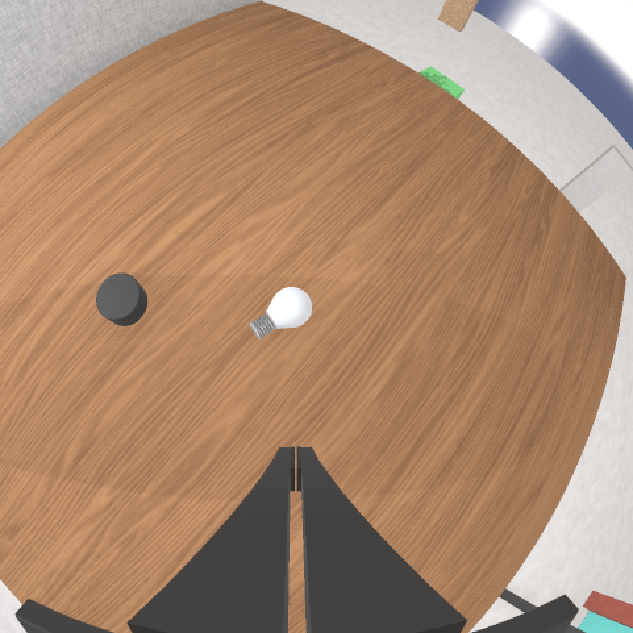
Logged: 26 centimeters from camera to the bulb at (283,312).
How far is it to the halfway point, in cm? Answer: 13 centimeters
